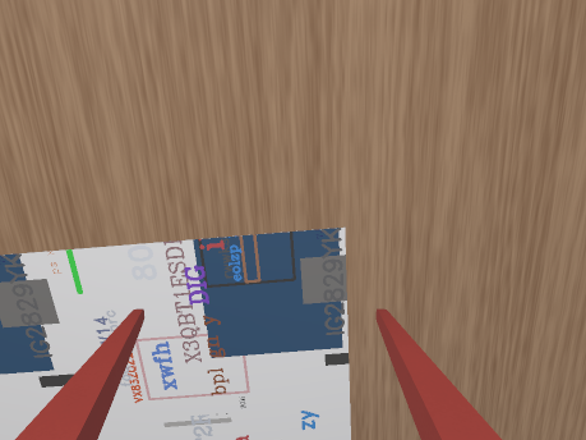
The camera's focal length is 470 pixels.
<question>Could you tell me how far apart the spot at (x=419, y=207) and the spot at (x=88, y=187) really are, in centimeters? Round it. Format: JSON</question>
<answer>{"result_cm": 15}</answer>
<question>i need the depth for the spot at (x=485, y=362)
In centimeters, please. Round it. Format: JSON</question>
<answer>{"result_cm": 25}</answer>
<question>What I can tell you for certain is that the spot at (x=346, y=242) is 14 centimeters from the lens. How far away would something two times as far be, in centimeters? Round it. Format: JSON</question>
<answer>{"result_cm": 28}</answer>
